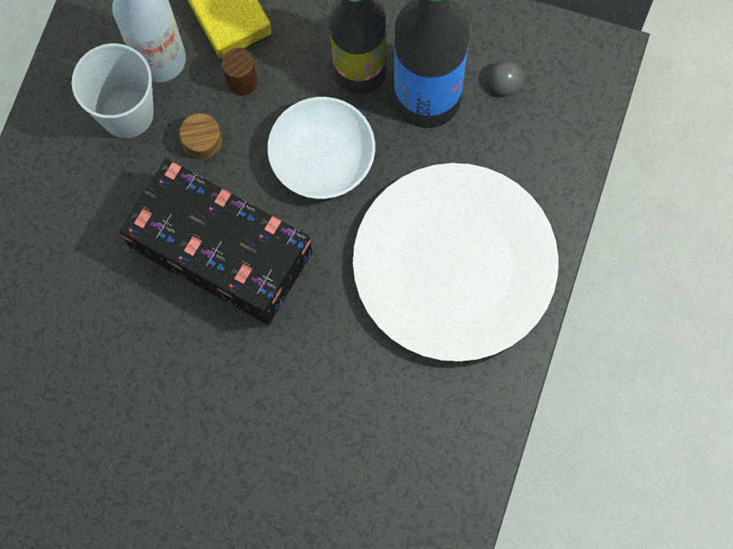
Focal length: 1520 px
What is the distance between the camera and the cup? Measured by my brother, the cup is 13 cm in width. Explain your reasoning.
Real span ≈ 13.0 cm (as stated)
Edge pixels: (85, 54), (151, 120)
Span in pixels = √((151 − 85)² + (120 − 54)²) = 93 px
Depth = focal length × real span / span in pixels = 1520 × 13.0 / 93 = 212.5 cm
